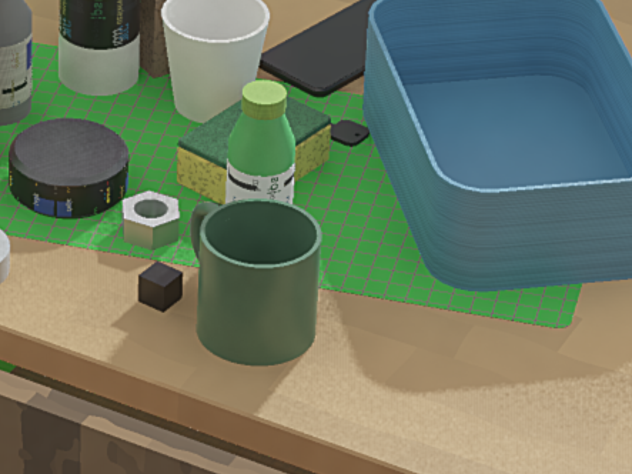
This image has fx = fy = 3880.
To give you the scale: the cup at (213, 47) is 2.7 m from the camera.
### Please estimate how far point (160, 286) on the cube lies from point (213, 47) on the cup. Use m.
0.22 m

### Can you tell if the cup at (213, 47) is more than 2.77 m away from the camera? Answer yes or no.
no

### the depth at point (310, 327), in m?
2.53 m

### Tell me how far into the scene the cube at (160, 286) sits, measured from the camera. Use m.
2.55 m

